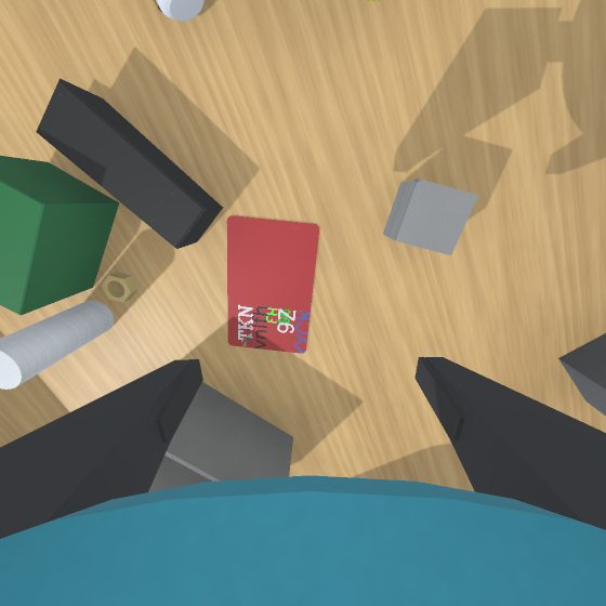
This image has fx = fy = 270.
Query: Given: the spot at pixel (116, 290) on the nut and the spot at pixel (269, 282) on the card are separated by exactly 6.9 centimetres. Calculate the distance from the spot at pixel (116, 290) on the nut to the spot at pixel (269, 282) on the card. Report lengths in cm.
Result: The answer is 6.9 centimetres.
